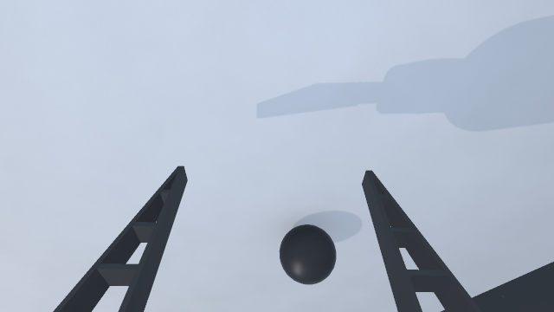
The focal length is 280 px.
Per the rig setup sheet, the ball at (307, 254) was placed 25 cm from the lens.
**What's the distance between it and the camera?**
25 cm

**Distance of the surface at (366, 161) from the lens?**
24.4 cm

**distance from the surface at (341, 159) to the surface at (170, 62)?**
14.9 cm

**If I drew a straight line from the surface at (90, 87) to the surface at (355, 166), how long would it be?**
20.7 cm

